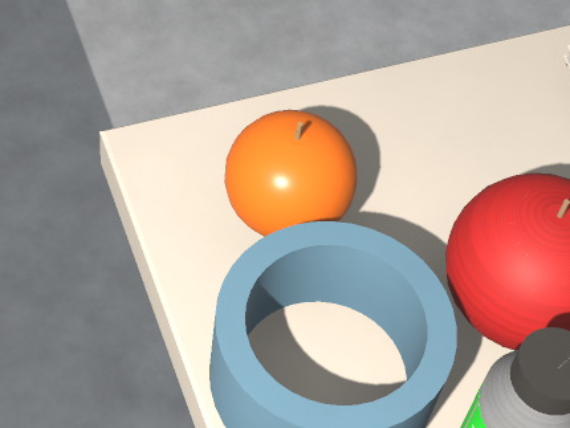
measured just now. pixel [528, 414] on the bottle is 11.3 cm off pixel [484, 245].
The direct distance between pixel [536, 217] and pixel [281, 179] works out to 14.7 cm.
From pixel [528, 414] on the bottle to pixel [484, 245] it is 11.3 cm.
